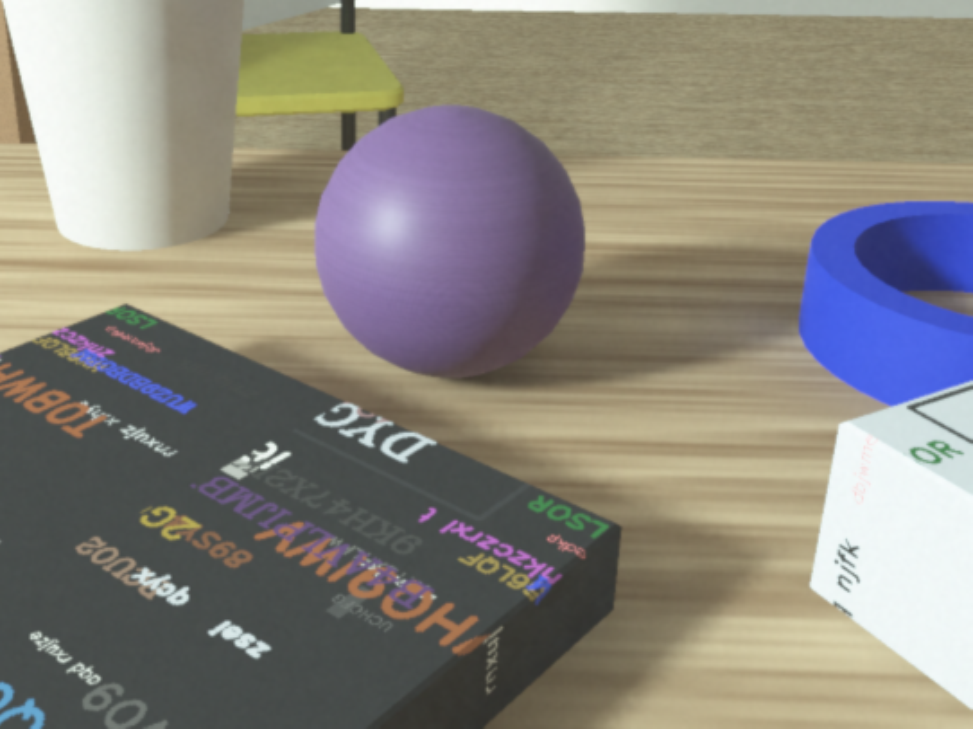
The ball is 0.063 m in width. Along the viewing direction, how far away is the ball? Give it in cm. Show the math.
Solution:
Physical size ≈ 6.3 cm (given)
Edge pixels: (315, 242), (584, 242)
Size in pixels = 584 - 315 = 269 px
Focal length ≈ 1240 px
Distance = focal length * physical size / size in pixels = 1240 * 6.3 / 269 = 29.0 cm
